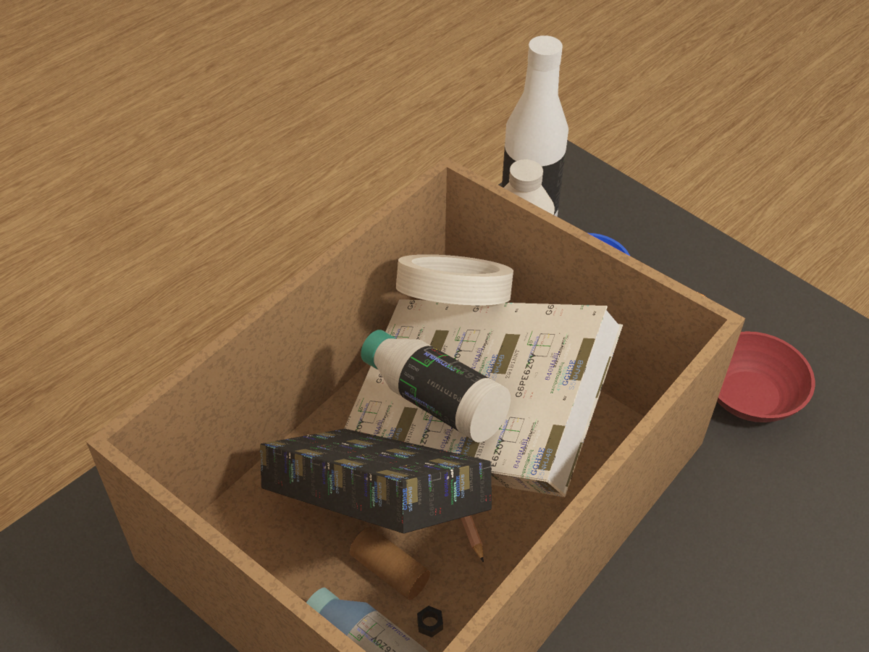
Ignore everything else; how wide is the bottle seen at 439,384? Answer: about 46 millimeters
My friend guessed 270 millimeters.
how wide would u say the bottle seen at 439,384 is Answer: about 46 millimeters
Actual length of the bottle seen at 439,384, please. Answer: about 132 millimeters
